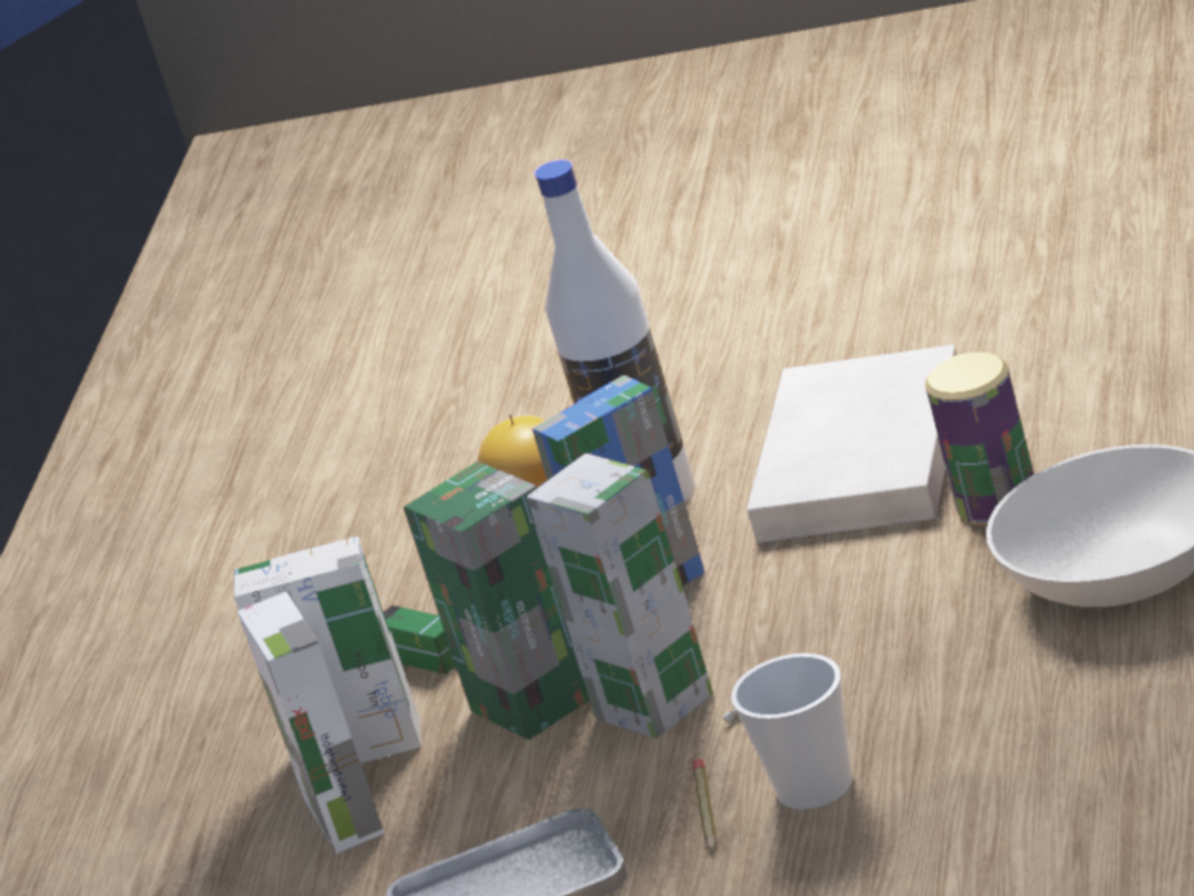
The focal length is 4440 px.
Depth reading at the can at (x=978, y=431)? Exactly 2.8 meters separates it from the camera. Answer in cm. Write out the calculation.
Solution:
Distance from the camera ≈ 280.0 cm, as given
No estimate is needed, so the answer is 280.0 cm.
